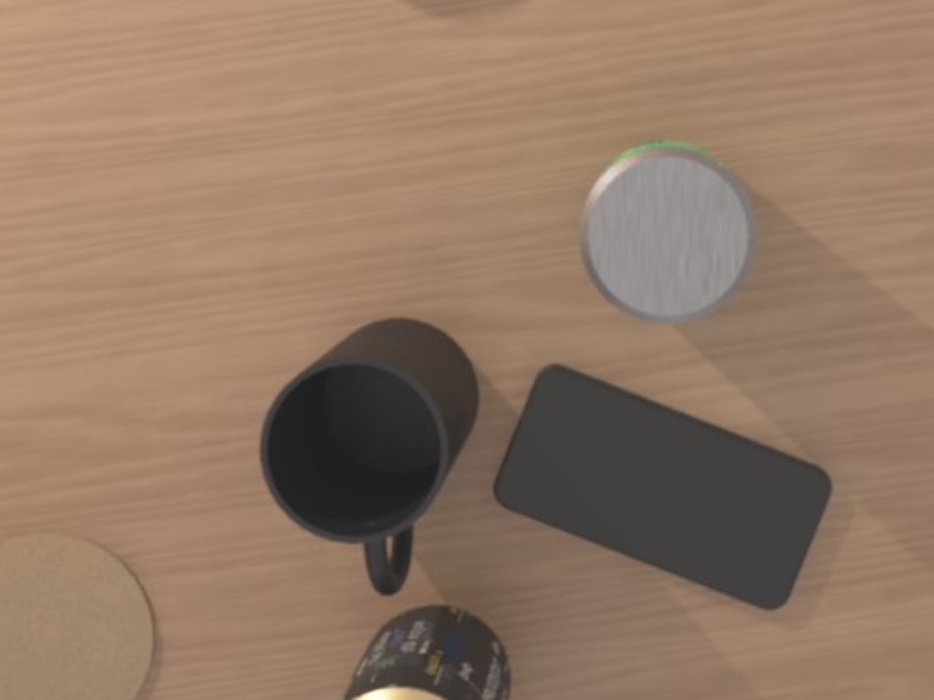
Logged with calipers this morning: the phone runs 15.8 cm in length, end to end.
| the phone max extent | 15.8 cm |
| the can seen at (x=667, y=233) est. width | 7.4 cm |
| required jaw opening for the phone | 7.8 cm |
